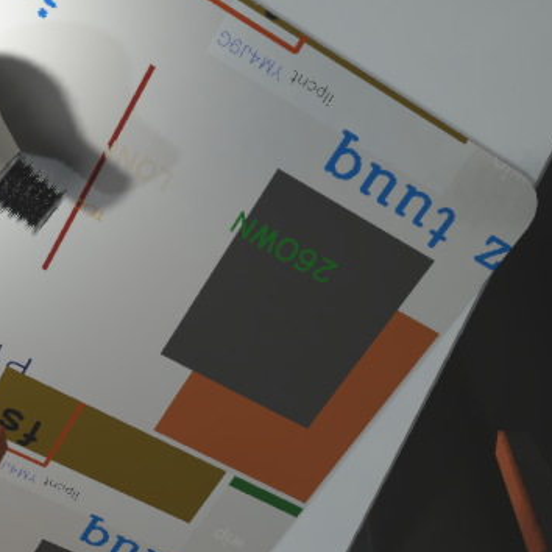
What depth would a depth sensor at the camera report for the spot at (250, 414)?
25.8 centimeters
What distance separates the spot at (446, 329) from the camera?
24.4 centimeters
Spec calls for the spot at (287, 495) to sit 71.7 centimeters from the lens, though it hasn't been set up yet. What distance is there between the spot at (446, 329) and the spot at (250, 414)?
7.3 centimeters
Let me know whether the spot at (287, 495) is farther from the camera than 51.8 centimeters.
No
